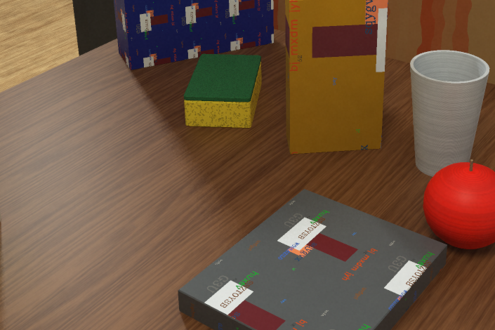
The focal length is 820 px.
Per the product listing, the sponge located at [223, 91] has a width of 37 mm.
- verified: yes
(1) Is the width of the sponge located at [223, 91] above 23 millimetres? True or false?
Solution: True.
